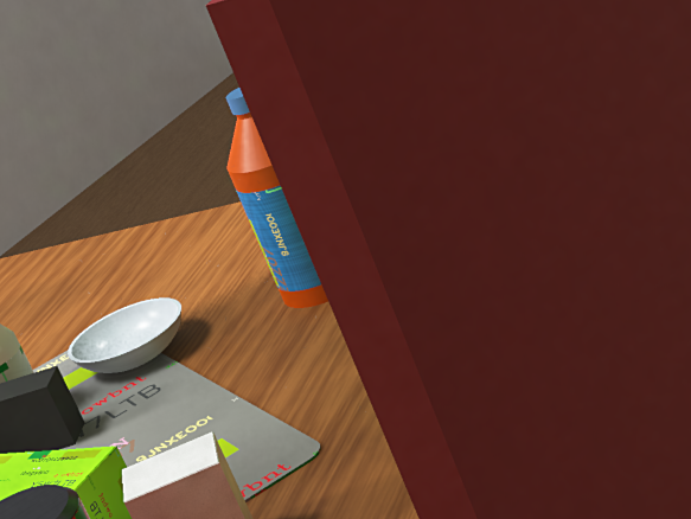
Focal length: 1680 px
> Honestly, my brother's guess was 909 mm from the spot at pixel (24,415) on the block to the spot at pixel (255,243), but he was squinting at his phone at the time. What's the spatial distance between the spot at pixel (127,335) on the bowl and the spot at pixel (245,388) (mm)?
Roughly 184 mm
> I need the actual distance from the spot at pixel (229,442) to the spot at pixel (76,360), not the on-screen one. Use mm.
Roughly 213 mm
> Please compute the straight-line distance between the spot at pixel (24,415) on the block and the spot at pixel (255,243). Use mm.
Roughly 320 mm
